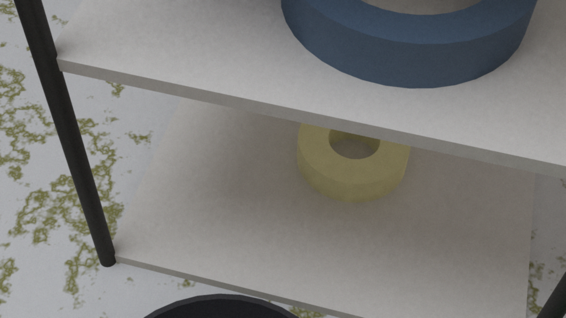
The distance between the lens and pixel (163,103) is 50.8 centimetres.
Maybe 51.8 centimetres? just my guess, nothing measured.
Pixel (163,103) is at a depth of 50.8 centimetres.
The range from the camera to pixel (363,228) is 43.9 centimetres.
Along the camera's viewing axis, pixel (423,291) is 41.4 centimetres out.
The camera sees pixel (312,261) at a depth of 42.5 centimetres.
